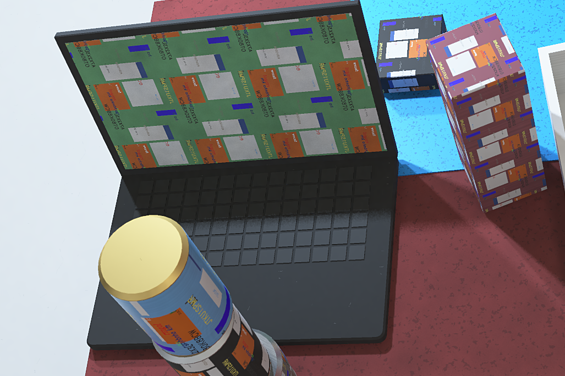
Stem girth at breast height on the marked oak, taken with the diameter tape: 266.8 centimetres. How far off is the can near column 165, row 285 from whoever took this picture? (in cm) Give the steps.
Physical size ≈ 7.2 cm
Edges: (132, 318), (201, 254)
Size in pixels = √((201 - 132)² + (318 - 254)²) = 94 px
Focal length ≈ 1130 px
Distance = focal length × physical size / size in pixels = 1130 × 7.2 / 94 = 86.6 cm
